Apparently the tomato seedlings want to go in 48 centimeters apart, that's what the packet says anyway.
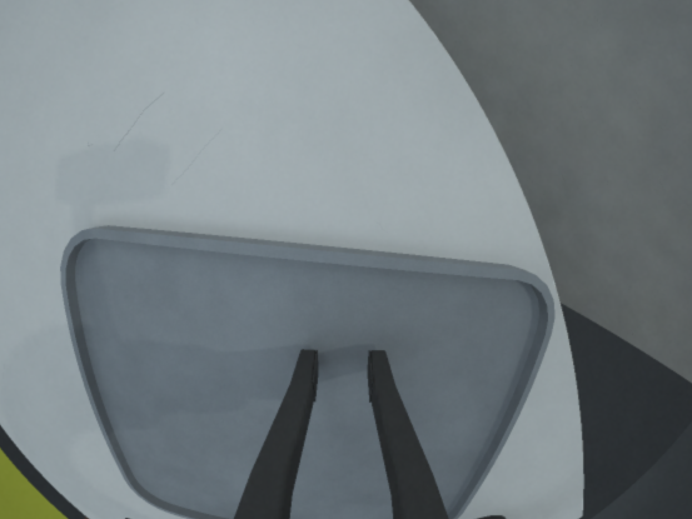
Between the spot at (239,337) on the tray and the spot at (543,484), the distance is 32 centimeters.
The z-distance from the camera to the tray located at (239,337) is 15 centimeters.
